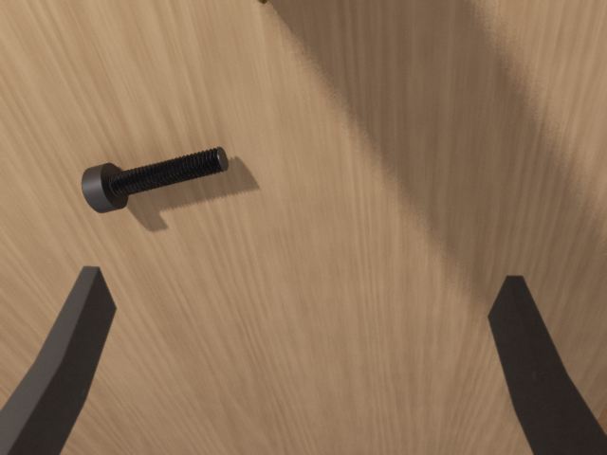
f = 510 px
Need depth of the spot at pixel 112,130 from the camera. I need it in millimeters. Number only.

393

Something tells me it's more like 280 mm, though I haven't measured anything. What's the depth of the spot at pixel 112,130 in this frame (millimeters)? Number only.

393

